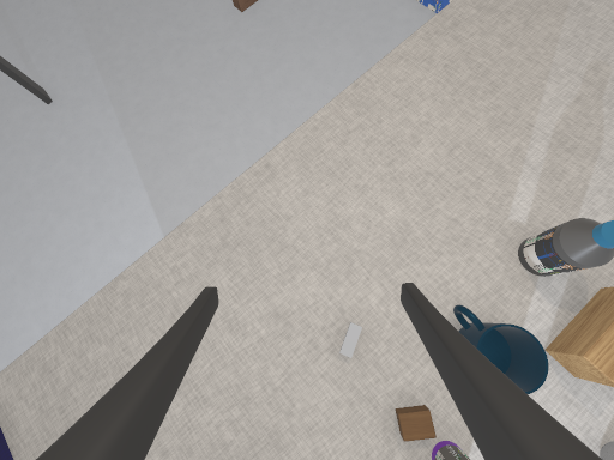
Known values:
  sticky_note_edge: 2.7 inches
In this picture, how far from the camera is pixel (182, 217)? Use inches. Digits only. 61.7
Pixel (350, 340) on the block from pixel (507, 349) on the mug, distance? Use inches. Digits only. 8.9
